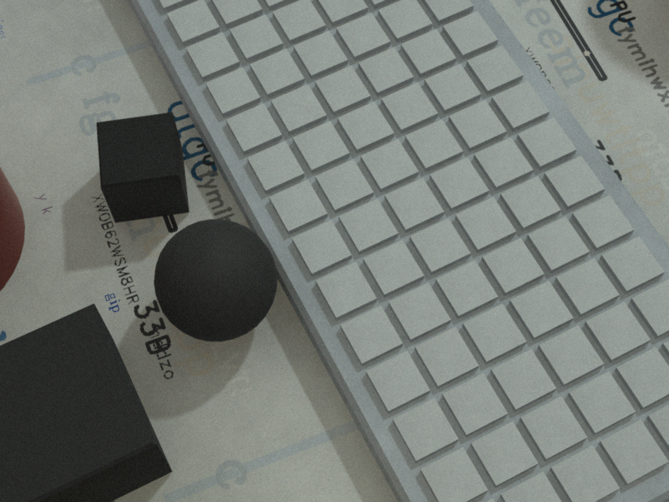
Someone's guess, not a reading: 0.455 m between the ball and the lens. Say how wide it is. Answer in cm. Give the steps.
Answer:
Distance from the camera ≈ 37.0 cm
Edge pixels: (172, 237), (258, 323)
Apparent size = √((258 − 172)² + (323 − 237)²) = 122 px
Focal length ≈ 1080 px
True size = distance from the camera × apparent size / focal length = 37.0 × 122 / 1080 = 4.2 cm
